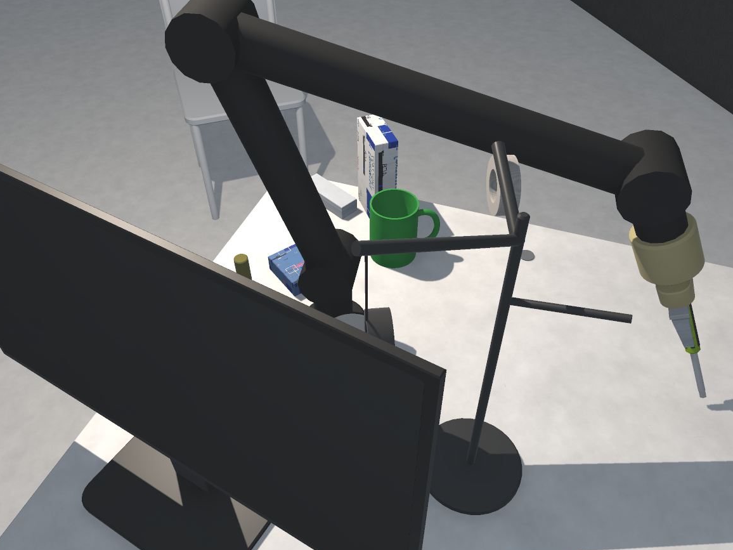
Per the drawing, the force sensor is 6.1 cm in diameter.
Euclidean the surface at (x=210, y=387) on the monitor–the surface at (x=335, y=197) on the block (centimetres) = 66.2
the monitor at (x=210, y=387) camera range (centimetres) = 53.3
